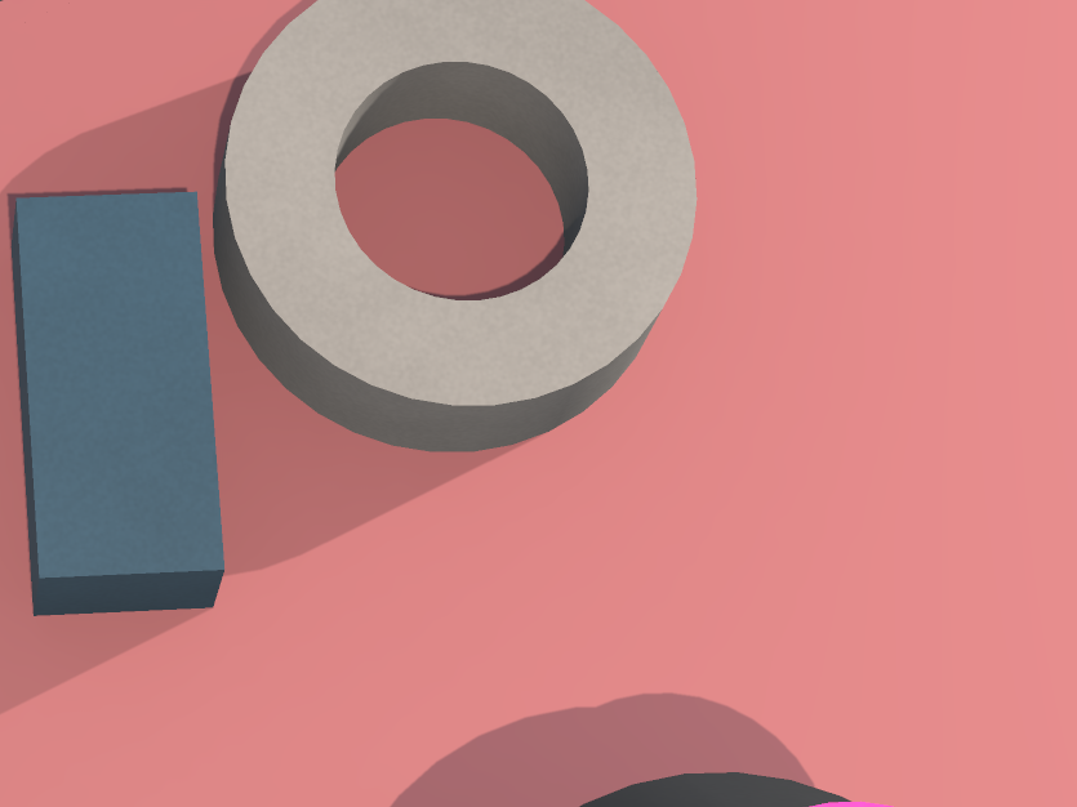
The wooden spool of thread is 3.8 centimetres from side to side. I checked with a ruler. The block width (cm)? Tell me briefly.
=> Probably around 2.4 centimetres.
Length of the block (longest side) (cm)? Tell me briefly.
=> Around 5.2 centimetres, longest side.
